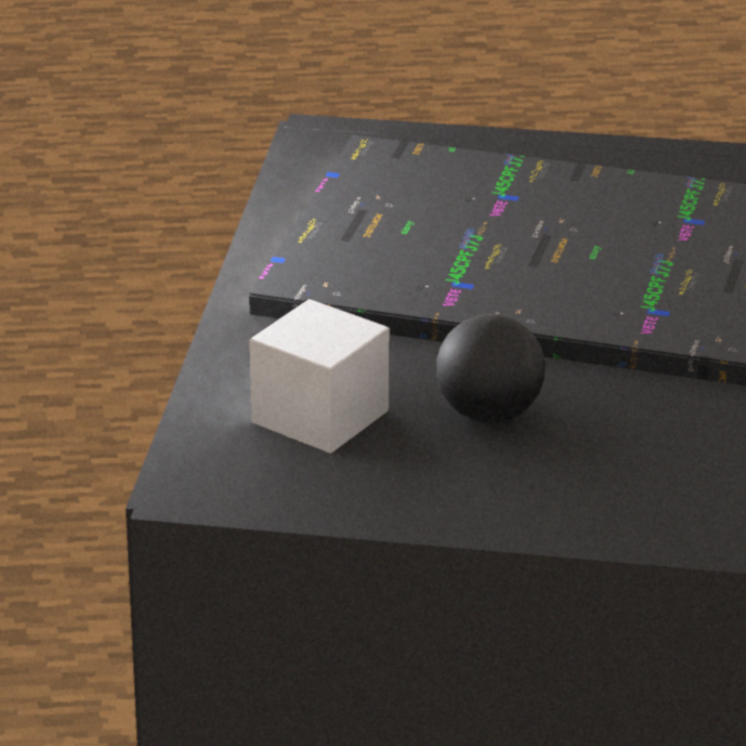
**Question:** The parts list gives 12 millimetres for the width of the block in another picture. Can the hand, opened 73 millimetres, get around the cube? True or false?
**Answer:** true

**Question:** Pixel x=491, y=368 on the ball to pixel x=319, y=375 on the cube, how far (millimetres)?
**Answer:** That's roughly 67 millimetres.

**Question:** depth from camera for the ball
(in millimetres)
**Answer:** Maybe 1092 millimetres.

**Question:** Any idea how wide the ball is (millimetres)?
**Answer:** That'd be about 42 millimetres.

